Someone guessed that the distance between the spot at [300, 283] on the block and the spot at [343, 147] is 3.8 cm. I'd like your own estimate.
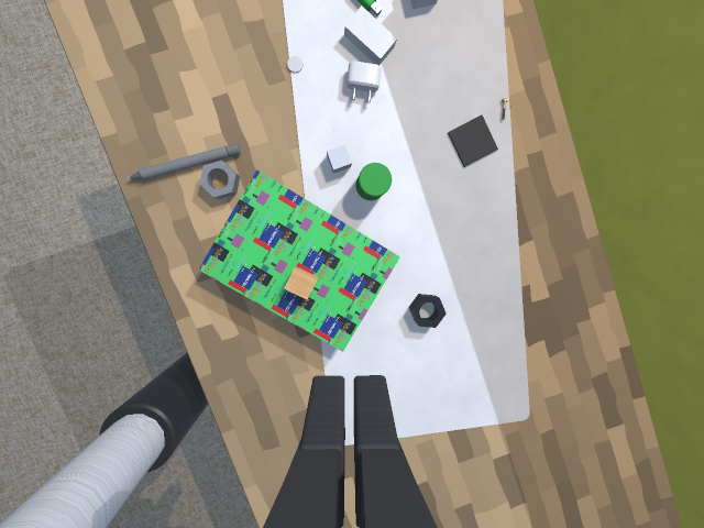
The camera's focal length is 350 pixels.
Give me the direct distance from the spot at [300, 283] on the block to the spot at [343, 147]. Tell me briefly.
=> Approximately 16.8 cm.
